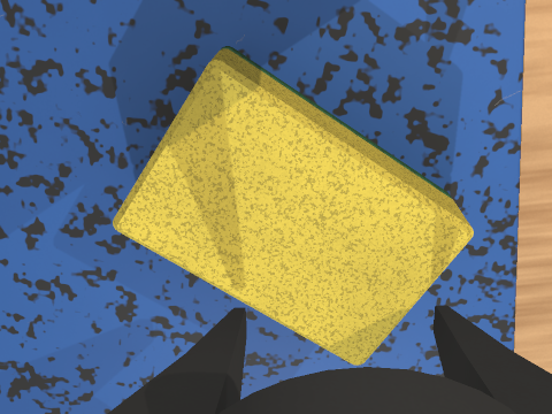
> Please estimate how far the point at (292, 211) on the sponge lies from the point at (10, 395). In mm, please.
154 millimeters
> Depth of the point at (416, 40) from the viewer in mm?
192 millimeters
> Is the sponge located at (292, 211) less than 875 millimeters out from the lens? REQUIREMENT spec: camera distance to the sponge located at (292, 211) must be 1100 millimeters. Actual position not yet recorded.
Yep
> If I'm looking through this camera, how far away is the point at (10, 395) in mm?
250 millimeters
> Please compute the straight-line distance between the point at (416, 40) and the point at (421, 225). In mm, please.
61 millimeters
